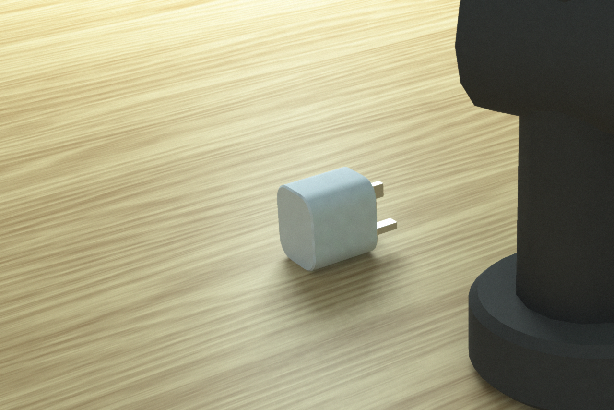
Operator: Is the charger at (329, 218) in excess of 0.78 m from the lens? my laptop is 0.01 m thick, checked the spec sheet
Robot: no
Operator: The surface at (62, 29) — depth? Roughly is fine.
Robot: about 1.11 m
